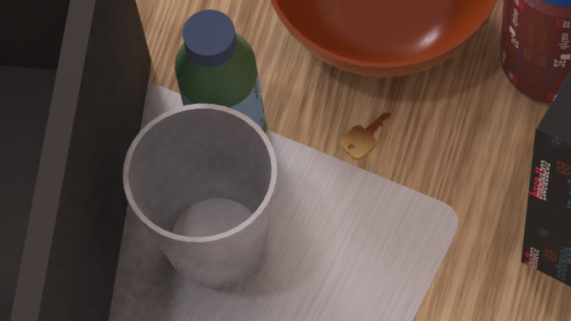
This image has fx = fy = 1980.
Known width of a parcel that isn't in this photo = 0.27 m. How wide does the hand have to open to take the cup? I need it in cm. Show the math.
Distance from the camera ≈ 111.5 cm
Edges: (151, 233), (272, 147)
Apparent size = √((272 - 151)² + (233 - 147)²) = 148 px
Real size = distance from the camera · apparent size / focal length = 111.5 · 148 / 1980 = 8.3 cm
